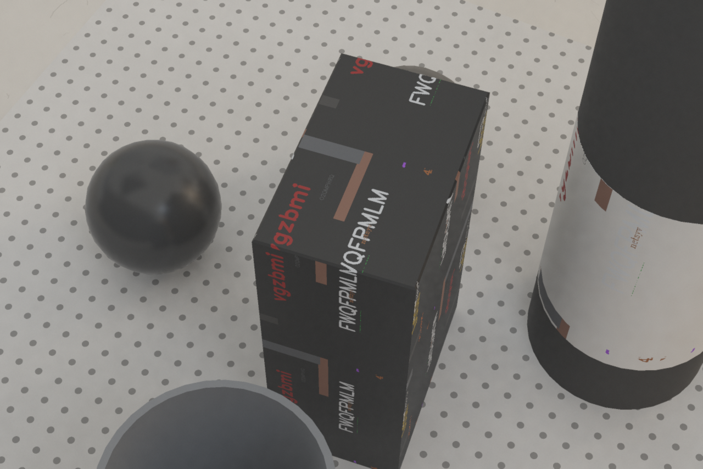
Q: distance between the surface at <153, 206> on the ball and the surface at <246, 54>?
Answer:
16.6 cm.
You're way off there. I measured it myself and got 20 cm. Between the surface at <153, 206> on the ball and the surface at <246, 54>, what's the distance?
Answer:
20 cm.
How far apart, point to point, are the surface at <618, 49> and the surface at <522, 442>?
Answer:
26.7 cm.
